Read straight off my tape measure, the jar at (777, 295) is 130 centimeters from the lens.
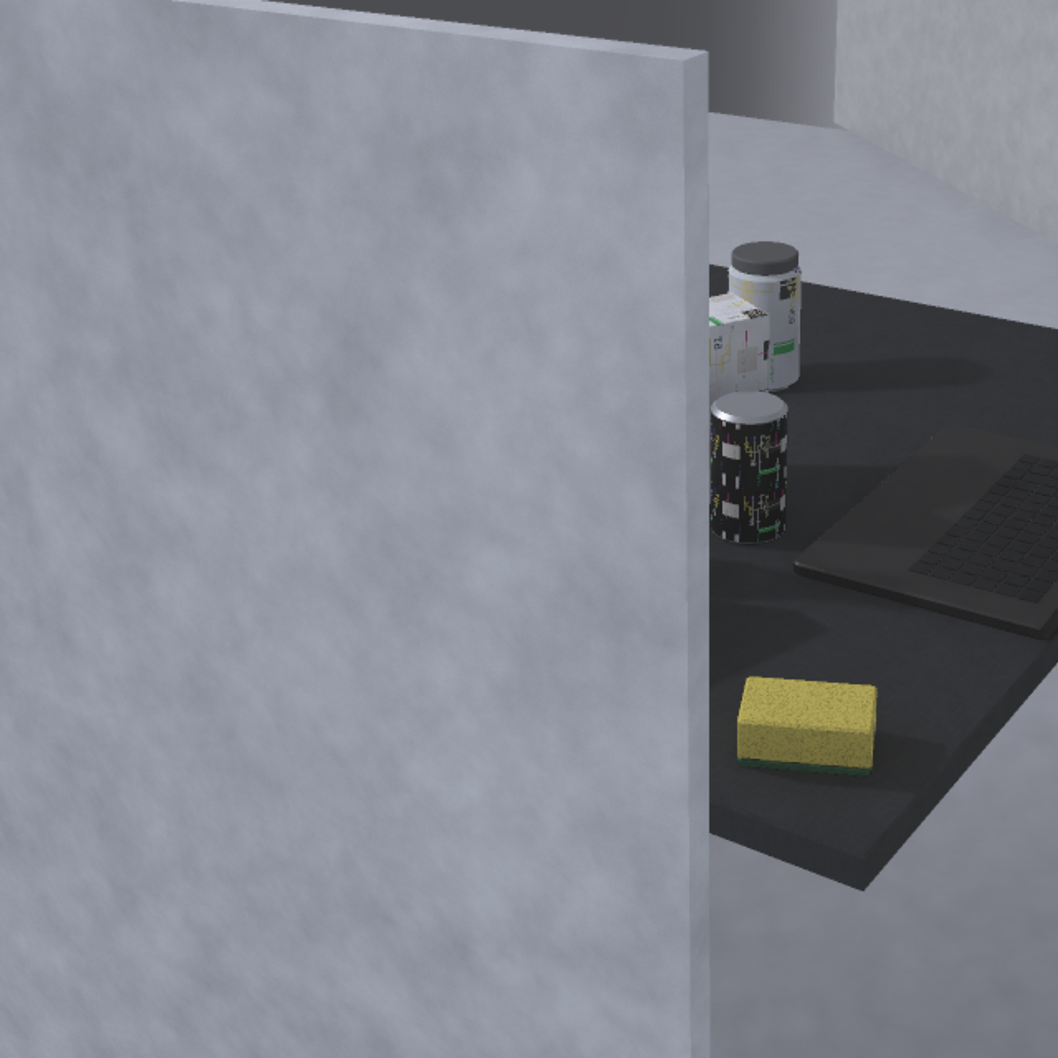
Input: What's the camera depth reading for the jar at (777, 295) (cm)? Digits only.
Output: 130
